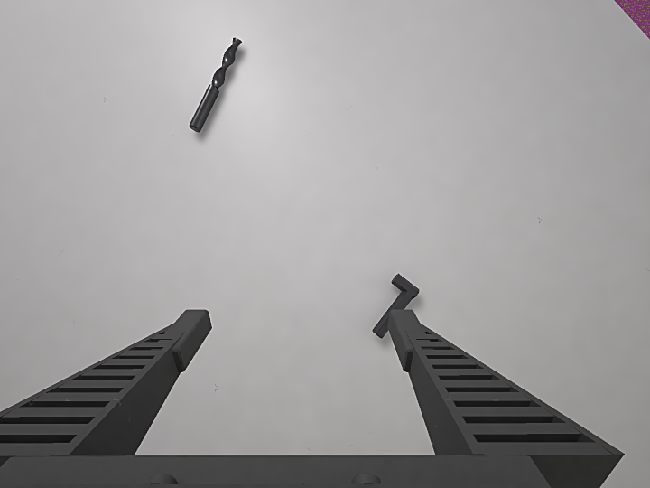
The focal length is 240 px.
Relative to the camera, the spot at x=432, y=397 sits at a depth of 6.2 cm.
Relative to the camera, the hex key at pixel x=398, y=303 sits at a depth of 17.8 cm.
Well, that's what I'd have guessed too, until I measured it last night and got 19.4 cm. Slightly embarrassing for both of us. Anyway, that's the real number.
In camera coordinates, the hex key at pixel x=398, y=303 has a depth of 19.4 cm.
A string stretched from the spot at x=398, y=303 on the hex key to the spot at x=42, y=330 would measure 32.2 cm.
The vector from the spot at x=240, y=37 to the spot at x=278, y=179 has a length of 16.8 cm.
